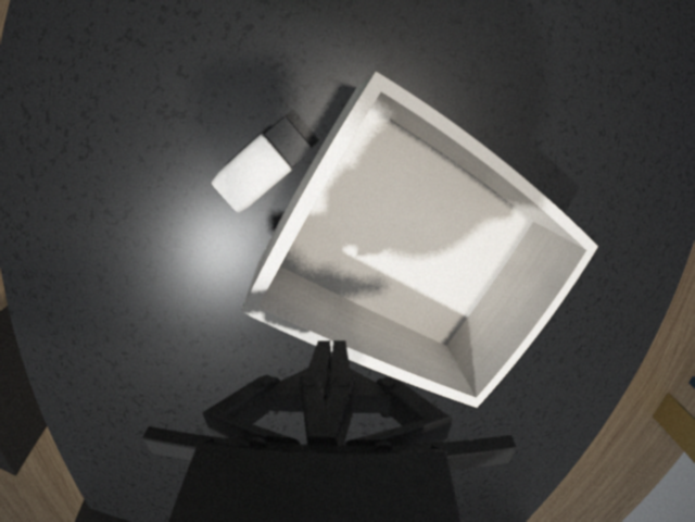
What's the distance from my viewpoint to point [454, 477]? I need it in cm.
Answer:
29.3 centimeters
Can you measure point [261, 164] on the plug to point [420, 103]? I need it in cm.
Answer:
8.2 centimeters
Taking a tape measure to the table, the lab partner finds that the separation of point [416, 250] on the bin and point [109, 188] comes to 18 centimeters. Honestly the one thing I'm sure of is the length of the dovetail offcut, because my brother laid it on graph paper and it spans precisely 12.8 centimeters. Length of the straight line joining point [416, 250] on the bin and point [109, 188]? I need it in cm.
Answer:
18 centimeters
